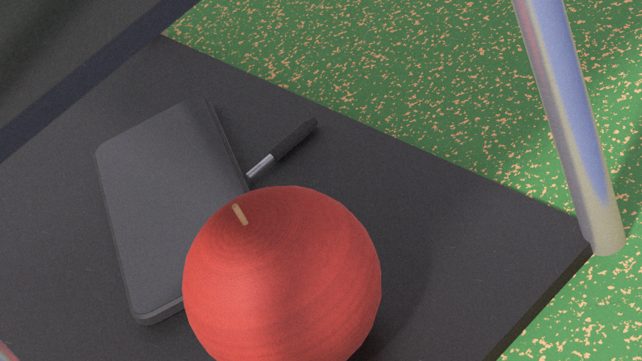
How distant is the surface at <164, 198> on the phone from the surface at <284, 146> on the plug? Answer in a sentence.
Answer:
From the surface at <284, 146> on the plug to the surface at <164, 198> on the phone it is 6.9 centimeters.
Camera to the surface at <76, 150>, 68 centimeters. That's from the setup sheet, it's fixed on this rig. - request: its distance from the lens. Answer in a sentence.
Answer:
The camera sees the surface at <76, 150> at a depth of 68 centimeters.
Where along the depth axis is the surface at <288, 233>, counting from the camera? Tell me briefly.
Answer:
The surface at <288, 233> is at a depth of 43 centimeters.
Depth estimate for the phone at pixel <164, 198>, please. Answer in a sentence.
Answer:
In camera coordinates, the phone at pixel <164, 198> has a depth of 59.4 centimeters.
